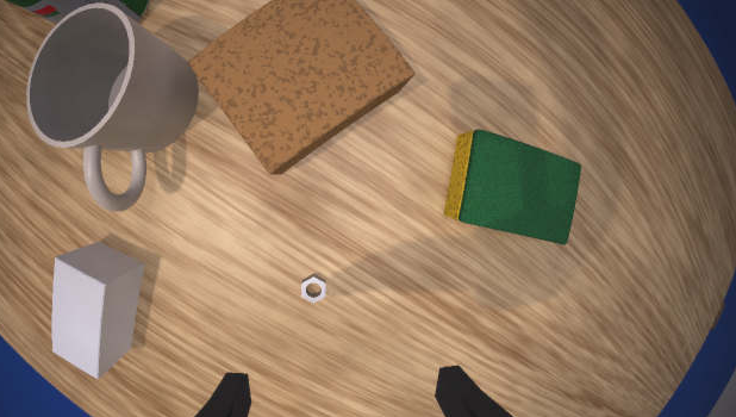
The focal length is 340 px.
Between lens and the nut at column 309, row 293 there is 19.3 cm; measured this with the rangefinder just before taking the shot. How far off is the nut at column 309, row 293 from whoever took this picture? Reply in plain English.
19.3 cm, as you mentioned.
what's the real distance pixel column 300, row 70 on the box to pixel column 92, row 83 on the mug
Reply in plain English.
It comes to 13.1 cm.
